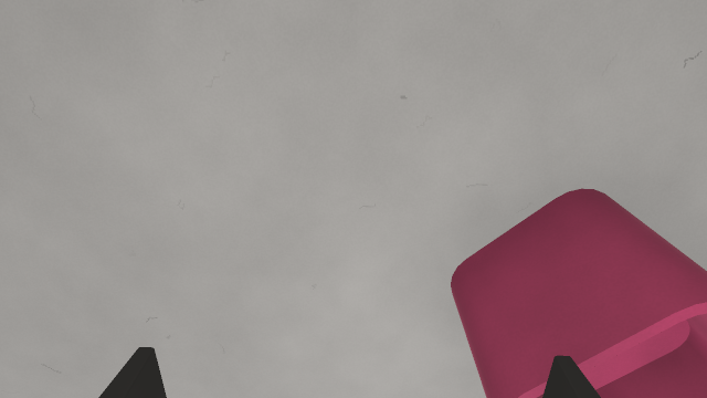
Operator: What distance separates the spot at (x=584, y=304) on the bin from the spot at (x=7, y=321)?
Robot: 9.7 inches
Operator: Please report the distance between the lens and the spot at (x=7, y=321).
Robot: 7.6 inches
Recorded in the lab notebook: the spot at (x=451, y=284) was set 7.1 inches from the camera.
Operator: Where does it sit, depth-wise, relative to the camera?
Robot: 7.1 inches
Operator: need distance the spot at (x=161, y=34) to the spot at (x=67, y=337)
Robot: 6.1 inches
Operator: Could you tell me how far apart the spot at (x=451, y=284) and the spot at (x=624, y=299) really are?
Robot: 2.9 inches
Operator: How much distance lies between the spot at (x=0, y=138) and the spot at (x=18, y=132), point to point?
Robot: 0.3 inches
